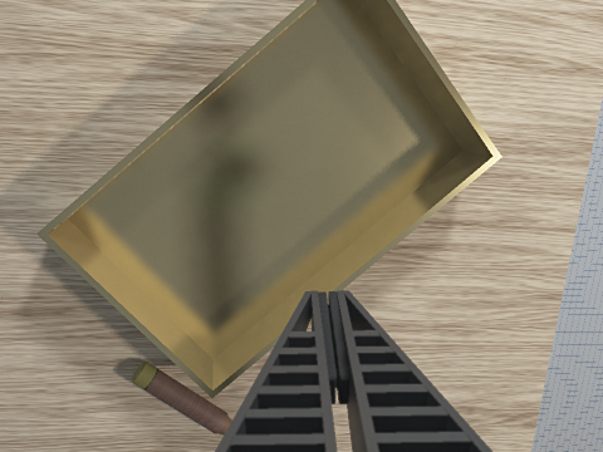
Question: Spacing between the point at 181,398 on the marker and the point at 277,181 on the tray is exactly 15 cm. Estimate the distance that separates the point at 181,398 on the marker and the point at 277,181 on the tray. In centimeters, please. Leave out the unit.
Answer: 15

